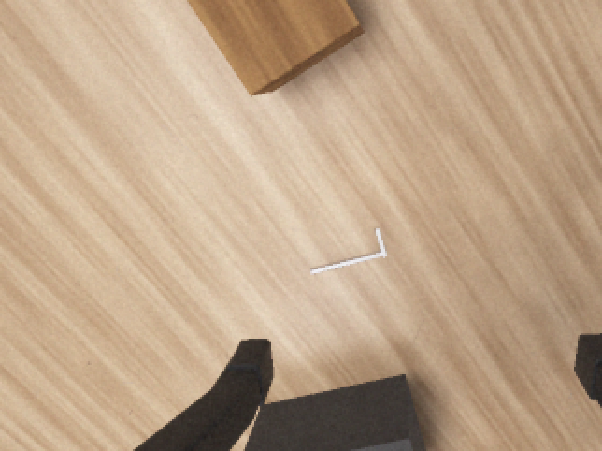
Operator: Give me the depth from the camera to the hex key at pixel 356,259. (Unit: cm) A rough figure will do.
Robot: The hex key at pixel 356,259 sits about 22 centimetres away.
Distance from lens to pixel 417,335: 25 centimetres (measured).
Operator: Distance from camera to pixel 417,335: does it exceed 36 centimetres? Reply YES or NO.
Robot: NO
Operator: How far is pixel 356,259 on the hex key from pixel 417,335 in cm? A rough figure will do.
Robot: It comes to 5 centimetres.
